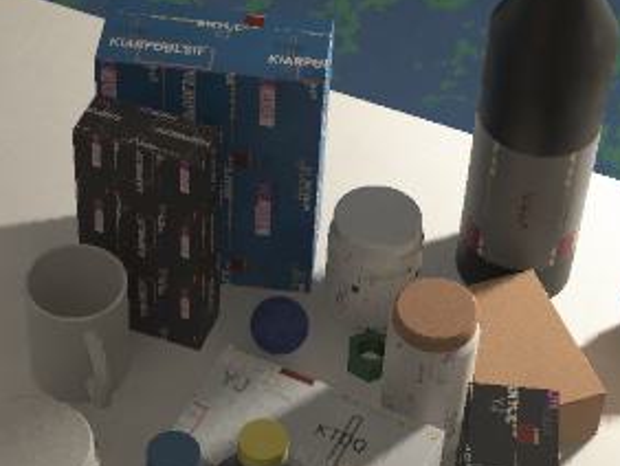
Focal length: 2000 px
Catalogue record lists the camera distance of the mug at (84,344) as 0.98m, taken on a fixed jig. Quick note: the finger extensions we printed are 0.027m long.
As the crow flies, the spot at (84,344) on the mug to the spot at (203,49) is 0.16m.
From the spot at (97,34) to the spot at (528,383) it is 0.37m.
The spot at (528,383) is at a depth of 0.99m.
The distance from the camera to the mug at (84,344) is 0.98m.
